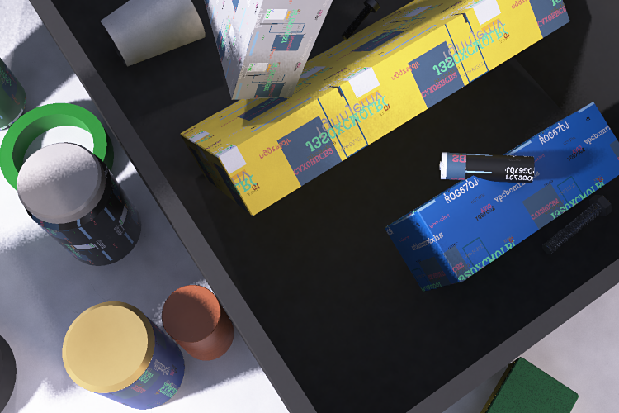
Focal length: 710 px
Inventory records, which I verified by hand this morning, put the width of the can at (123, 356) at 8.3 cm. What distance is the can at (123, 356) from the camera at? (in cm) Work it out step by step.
Real span = 8.3 cm (as stated)
Edges: (108, 397), (142, 312)
Span in the image = sqrt((142 - 108)^2 + (397 - 312)^2) = 92 px
Distance = focal length * real span / span in the image = 710 * 8.3 / 92 = 64.1 cm
